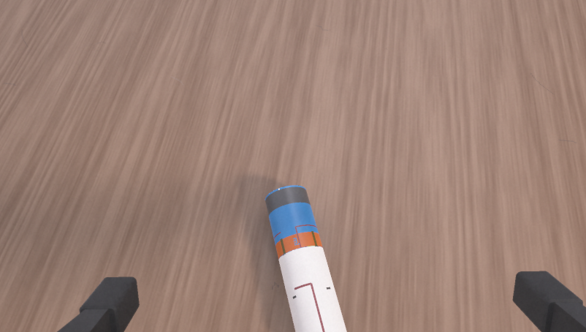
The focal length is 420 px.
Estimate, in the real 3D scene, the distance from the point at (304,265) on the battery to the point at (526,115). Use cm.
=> 15.5
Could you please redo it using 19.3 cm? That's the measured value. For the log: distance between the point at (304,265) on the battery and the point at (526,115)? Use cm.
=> 19.3
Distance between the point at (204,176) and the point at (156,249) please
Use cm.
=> 5.5
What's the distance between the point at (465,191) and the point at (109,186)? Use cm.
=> 23.4
